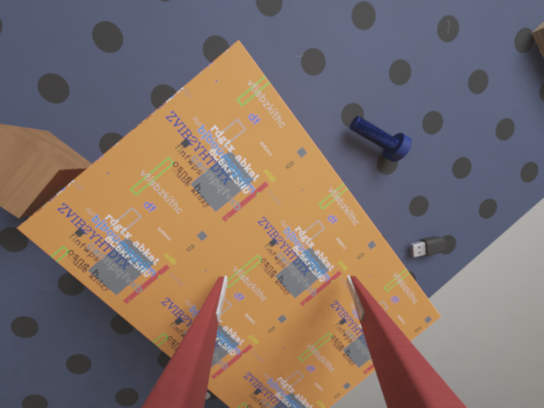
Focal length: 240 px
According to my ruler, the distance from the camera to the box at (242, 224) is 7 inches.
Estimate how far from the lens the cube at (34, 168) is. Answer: approximately 7.4 inches
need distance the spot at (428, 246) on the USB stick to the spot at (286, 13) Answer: approximately 11.8 inches
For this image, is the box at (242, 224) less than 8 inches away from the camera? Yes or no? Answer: yes
